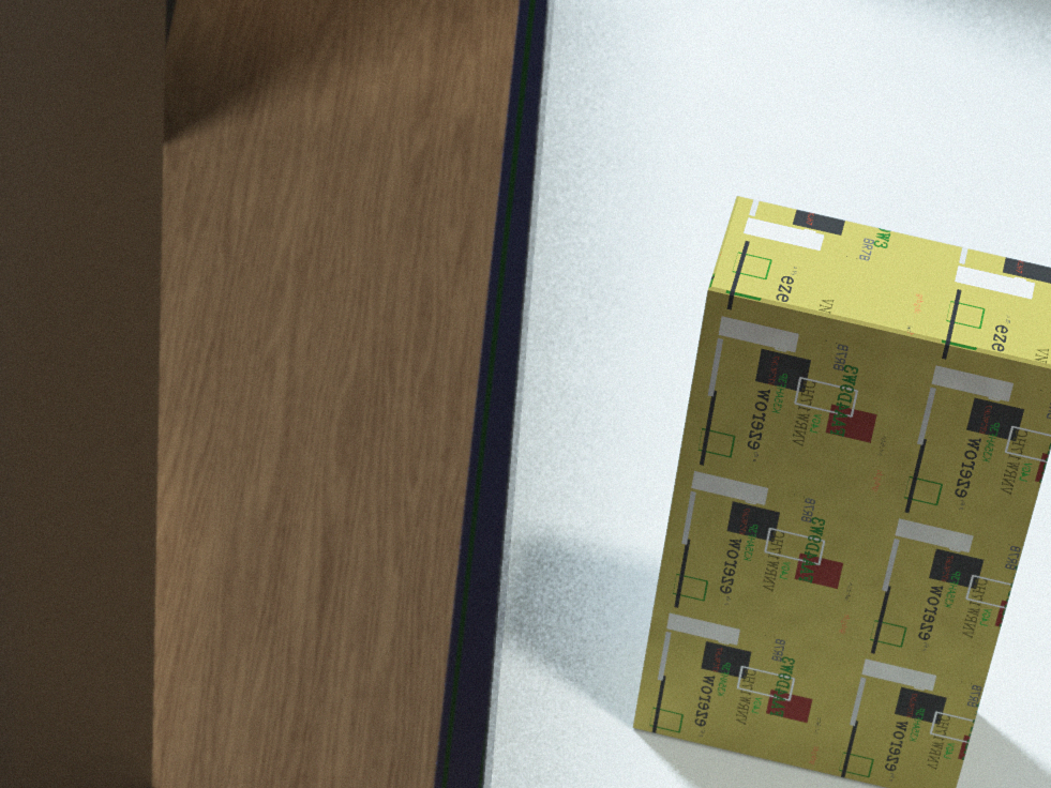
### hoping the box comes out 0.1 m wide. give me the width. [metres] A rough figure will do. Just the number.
0.09

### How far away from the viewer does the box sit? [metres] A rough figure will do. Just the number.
0.88

